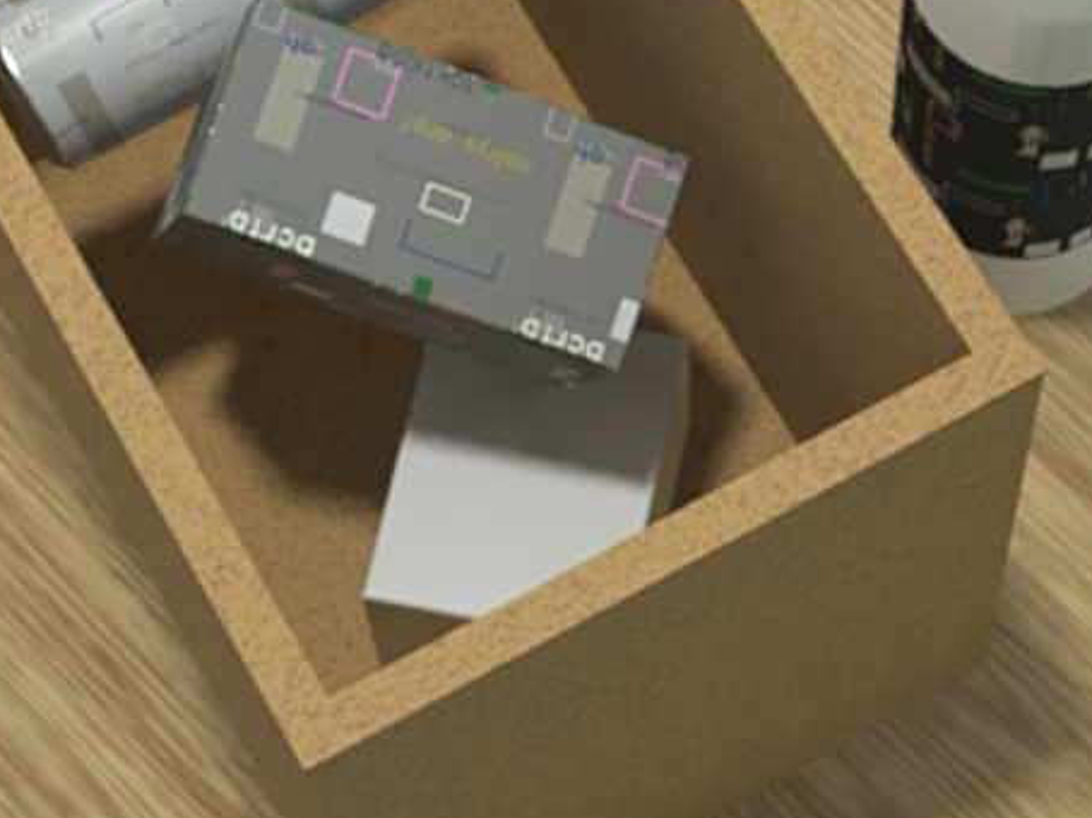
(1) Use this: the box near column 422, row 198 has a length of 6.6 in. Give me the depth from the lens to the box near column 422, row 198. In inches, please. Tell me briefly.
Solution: 50.8 in.
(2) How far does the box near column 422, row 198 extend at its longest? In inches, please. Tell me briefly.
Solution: 6.6 in end to end.
